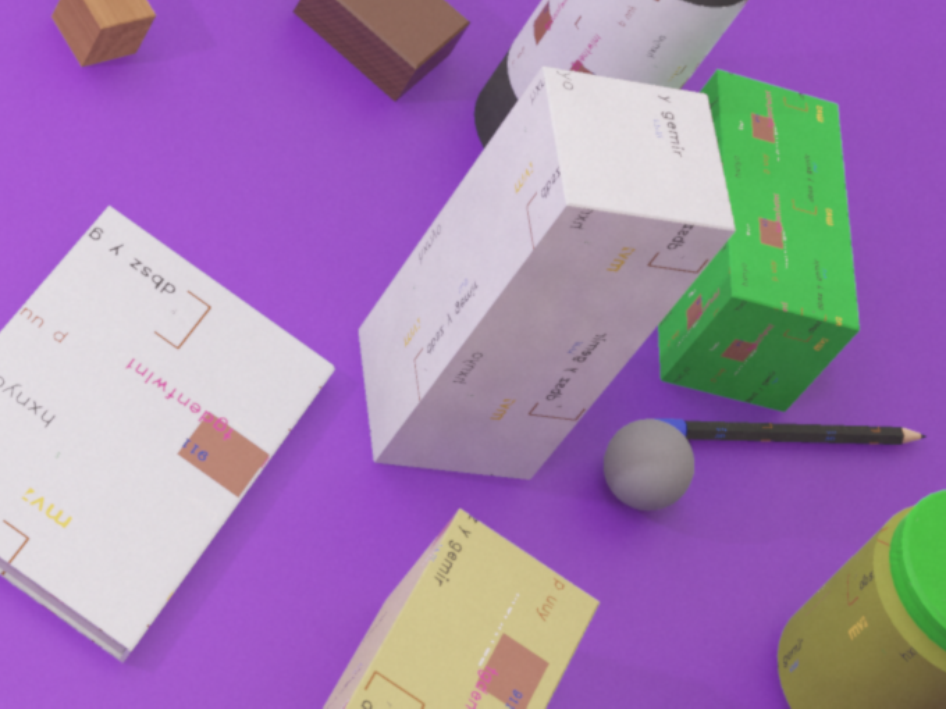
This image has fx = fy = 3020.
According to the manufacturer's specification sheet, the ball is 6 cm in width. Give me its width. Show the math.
Real span ≈ 6.0 cm, as given
No estimate is needed, so the answer is 6.0 cm.
